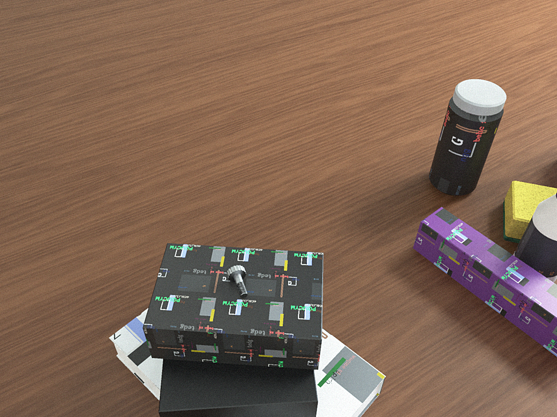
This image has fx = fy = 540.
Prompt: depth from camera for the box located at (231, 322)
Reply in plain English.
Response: The depth is 39 cm.

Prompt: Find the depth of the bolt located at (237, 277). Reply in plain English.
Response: Close to 41 cm.

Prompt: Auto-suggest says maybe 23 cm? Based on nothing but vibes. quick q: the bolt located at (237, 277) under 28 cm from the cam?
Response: no

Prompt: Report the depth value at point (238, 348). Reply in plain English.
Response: Approximately 40 cm.

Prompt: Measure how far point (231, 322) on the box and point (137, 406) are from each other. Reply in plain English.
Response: They're about 16 cm apart.

